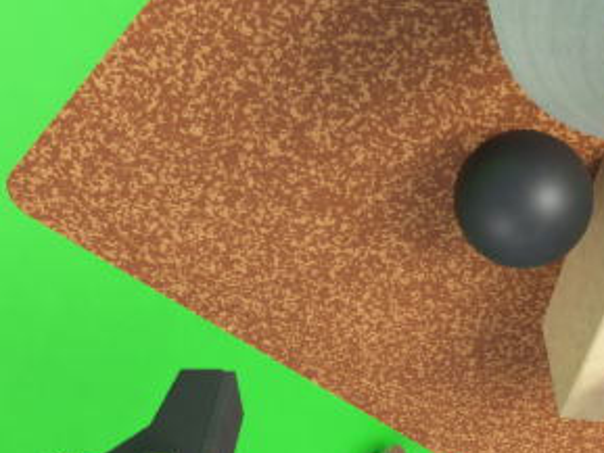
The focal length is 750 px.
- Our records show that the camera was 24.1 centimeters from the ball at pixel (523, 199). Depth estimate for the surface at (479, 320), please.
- The camera is 34.2 centimeters from the surface at (479, 320).
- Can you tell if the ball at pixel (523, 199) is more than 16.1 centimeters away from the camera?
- Yes
